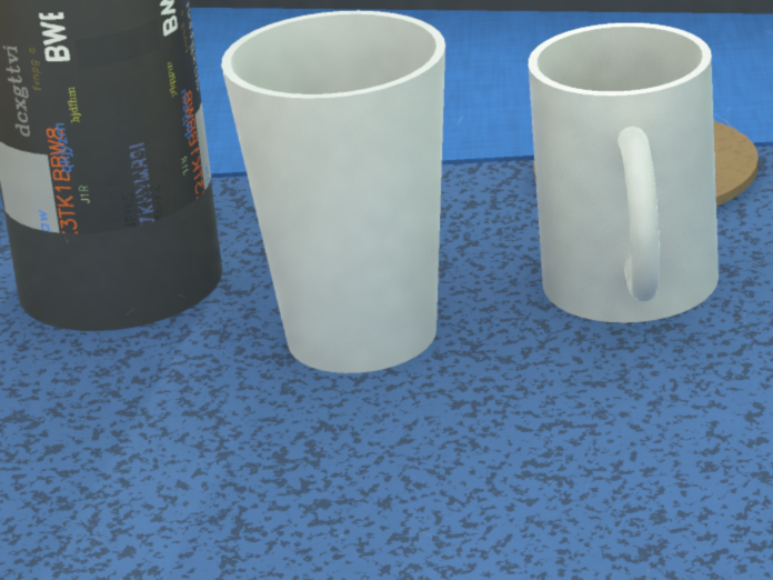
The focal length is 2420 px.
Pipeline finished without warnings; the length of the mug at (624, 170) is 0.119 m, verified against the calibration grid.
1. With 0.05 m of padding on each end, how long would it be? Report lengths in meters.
0.219 m
